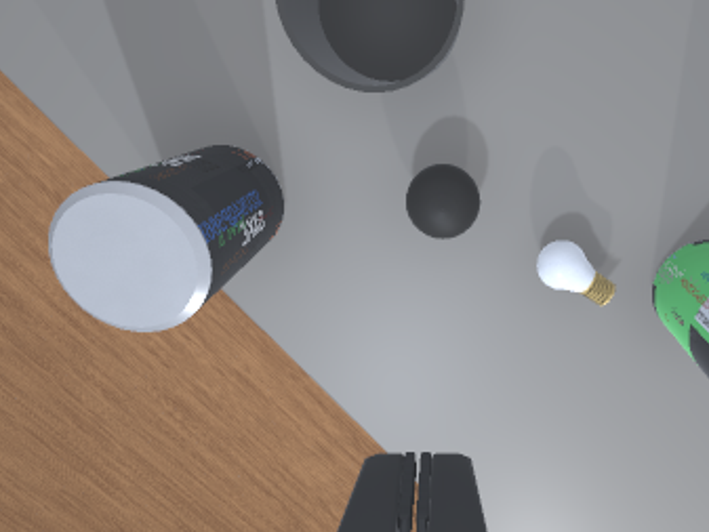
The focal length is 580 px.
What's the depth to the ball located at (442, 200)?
The camera sees the ball located at (442, 200) at a depth of 12.2 inches.
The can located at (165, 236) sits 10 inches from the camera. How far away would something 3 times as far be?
That comes to 30 inches.
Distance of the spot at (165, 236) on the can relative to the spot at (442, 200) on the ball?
Going straight from the spot at (442, 200) on the ball to the spot at (165, 236) on the can covers 5.4 inches.
